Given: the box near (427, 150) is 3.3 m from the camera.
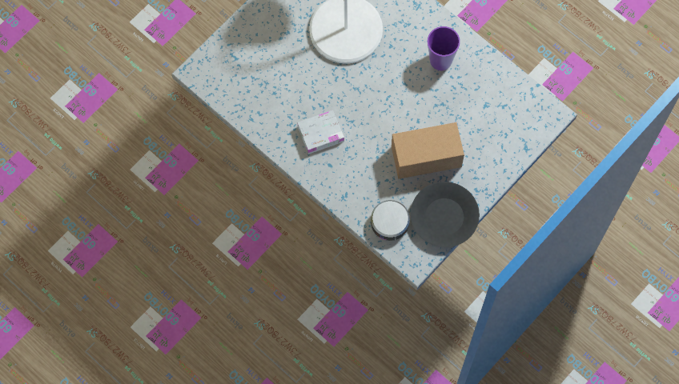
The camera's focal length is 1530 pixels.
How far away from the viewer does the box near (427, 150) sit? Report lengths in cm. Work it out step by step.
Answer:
Distance from the camera: about 330.0 cm, as given
There's nothing to calculate: the depth is 330.0 cm.
